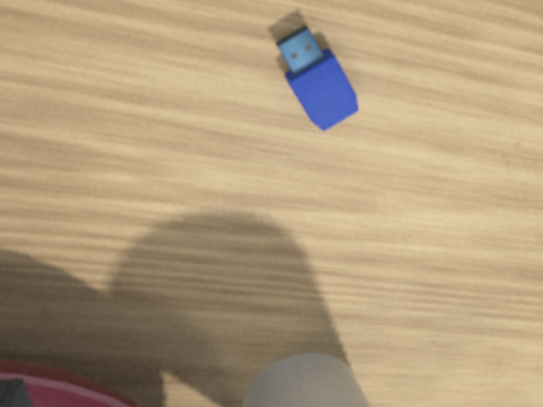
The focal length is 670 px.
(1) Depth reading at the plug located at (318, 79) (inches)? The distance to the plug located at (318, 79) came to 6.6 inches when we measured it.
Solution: 6.6 inches
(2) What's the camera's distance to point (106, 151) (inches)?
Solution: 7 inches
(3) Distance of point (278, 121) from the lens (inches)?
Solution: 7.1 inches
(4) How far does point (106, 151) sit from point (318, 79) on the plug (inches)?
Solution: 2.3 inches
